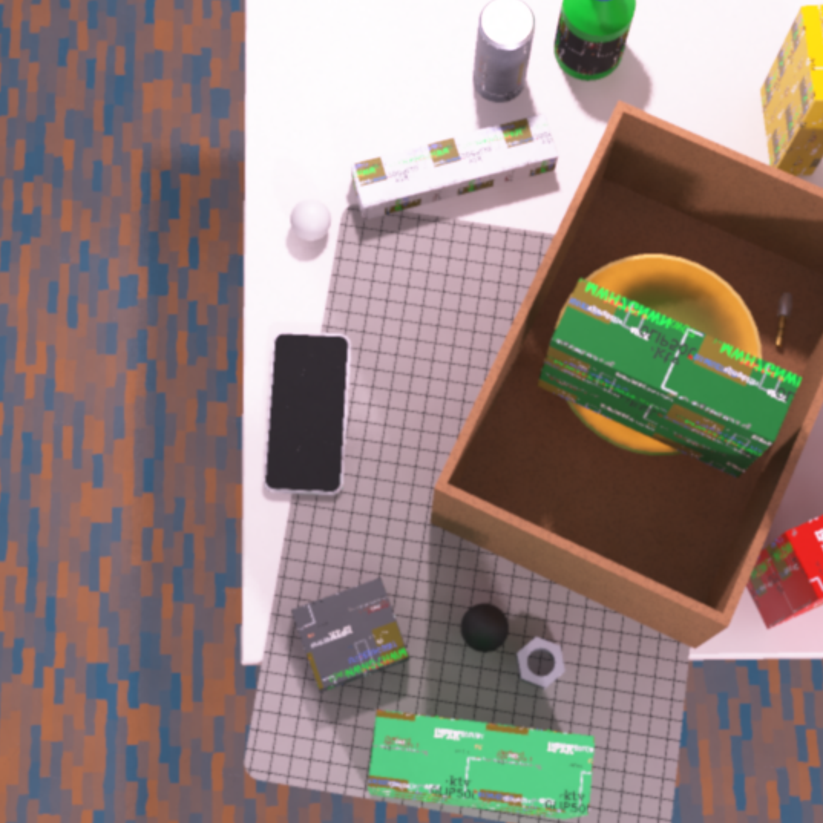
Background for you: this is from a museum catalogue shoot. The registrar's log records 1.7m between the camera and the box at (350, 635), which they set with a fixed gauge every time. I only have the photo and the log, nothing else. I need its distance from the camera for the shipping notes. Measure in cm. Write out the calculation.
Depth ≈ 170.0 cm (from the question)
So the depth is 170.0 cm.
